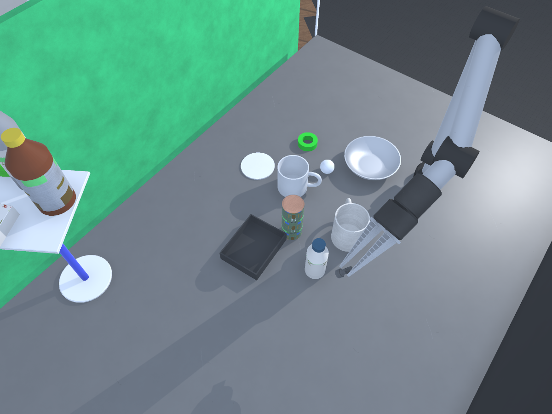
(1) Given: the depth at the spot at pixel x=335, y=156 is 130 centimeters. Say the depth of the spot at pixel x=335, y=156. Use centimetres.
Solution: That's 130 cm.
